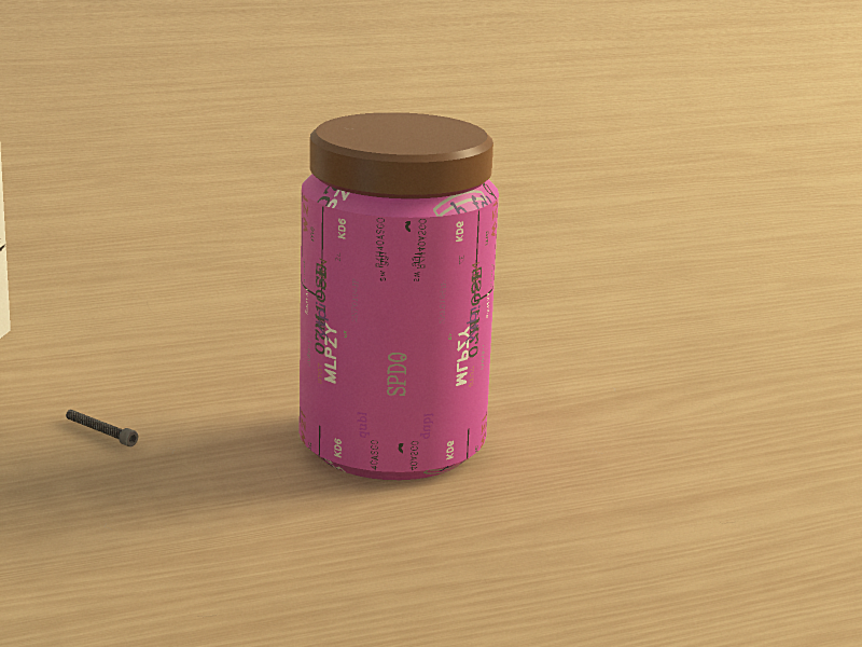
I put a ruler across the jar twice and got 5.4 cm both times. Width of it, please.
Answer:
5.4 cm
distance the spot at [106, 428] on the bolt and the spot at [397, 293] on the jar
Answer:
Straight line: 10.5 cm.
